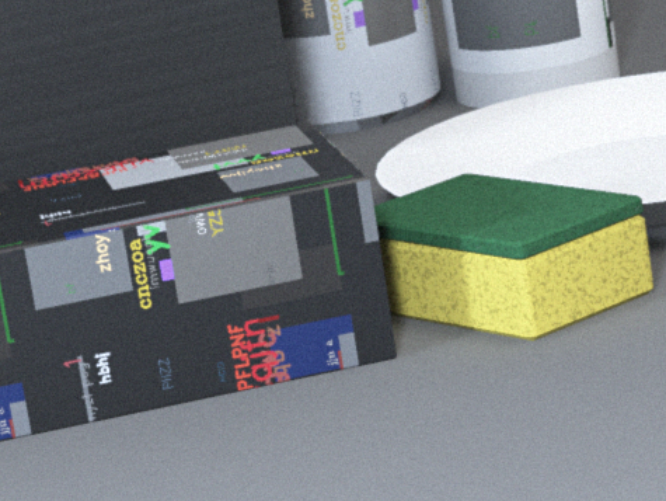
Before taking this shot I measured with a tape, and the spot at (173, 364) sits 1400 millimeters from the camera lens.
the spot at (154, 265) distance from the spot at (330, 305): 75 millimeters.
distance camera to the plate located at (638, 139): 1694 millimeters.
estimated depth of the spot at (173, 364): 1400 millimeters.
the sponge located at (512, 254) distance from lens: 1405 millimeters.
